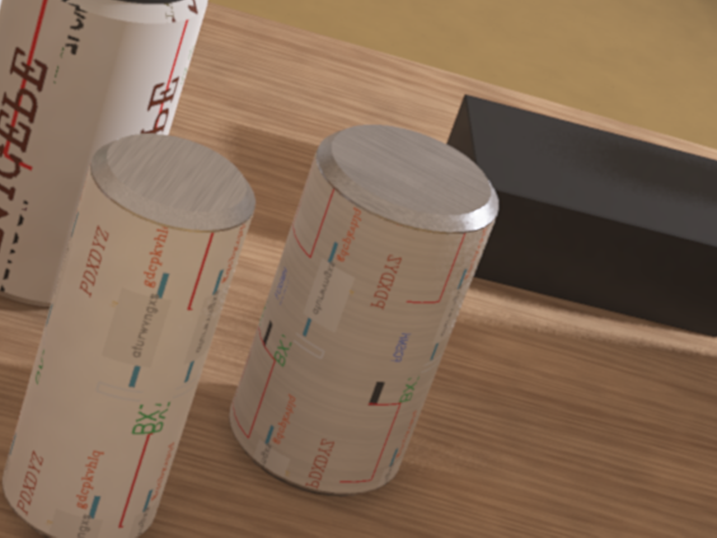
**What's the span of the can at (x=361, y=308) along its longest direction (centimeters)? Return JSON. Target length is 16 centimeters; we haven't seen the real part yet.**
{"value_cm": 13}

